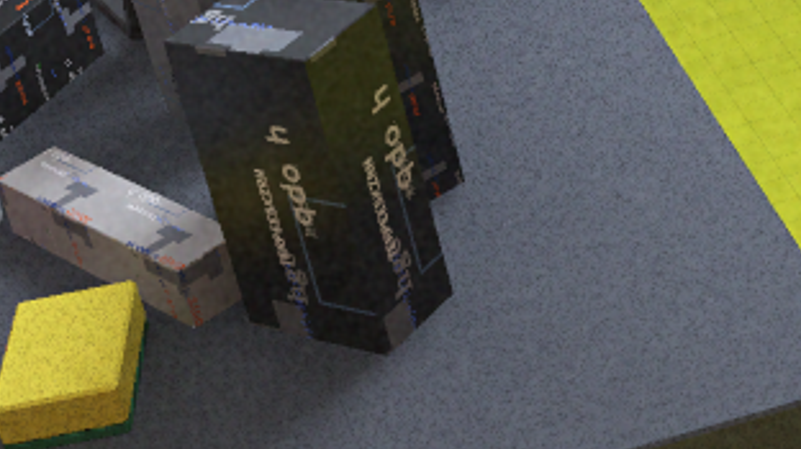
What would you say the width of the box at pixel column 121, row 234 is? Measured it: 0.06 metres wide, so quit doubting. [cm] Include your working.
True size = 6.0 cm (from the question)
No estimate is needed, so the answer is 6.0 cm.
